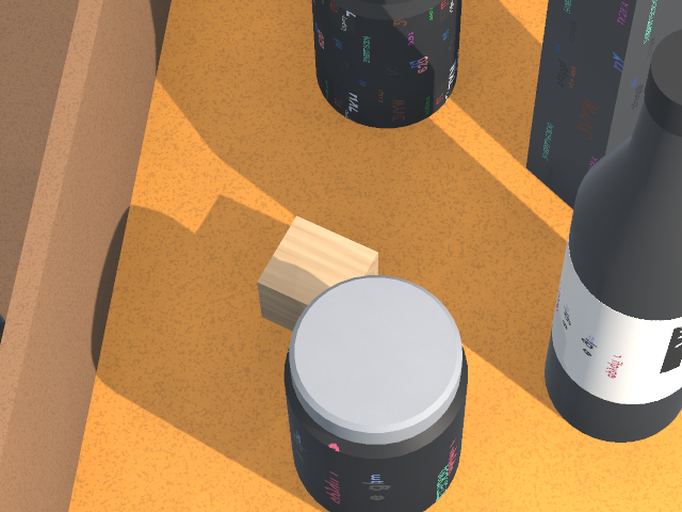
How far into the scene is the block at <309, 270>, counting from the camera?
The depth is 762 millimeters.
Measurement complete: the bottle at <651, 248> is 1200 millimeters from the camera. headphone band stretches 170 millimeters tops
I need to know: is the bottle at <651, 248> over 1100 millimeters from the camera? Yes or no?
yes
